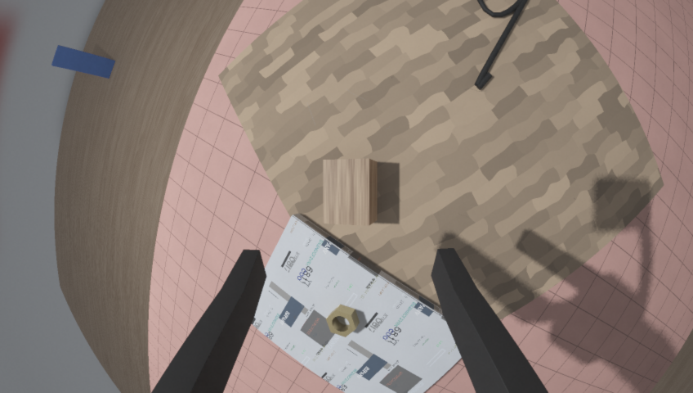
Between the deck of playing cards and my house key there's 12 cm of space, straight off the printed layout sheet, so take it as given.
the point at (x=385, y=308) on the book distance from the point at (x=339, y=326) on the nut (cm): 4.8
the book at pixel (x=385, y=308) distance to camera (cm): 22.7
